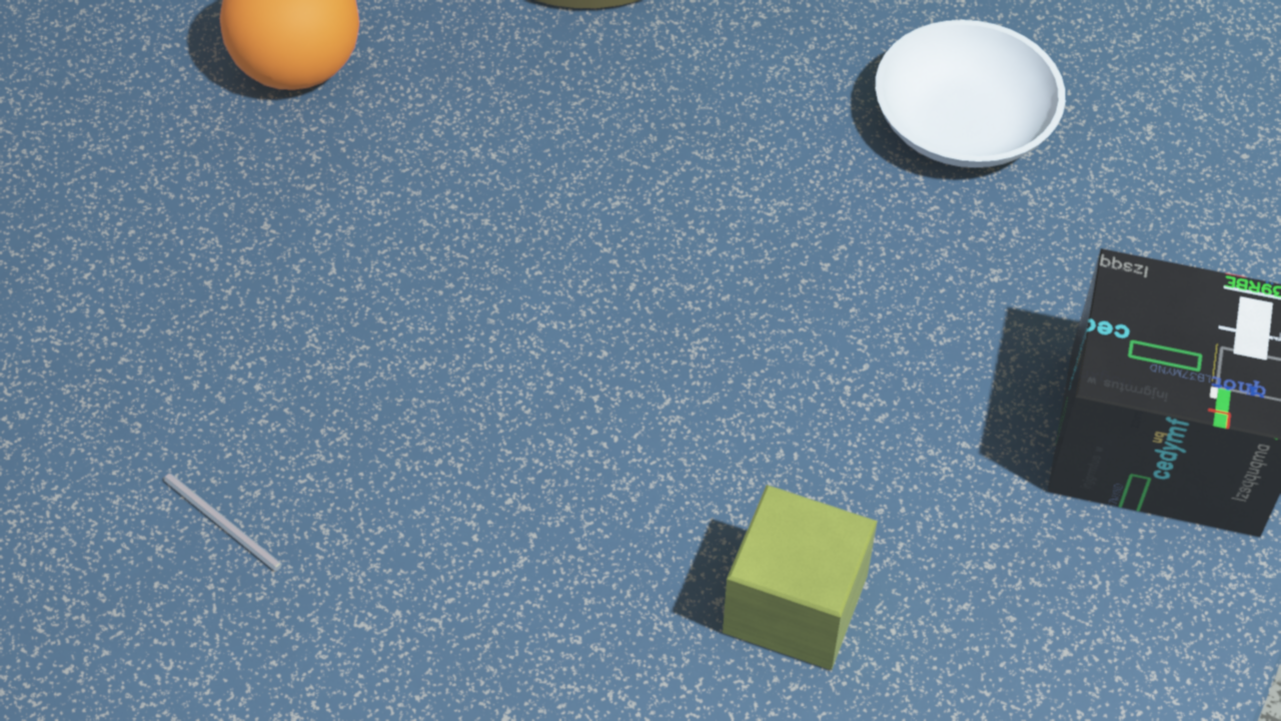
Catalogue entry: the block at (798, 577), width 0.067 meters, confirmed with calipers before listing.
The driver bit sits 1.201 meters from the camera.
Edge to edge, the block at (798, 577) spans 0.067 meters.
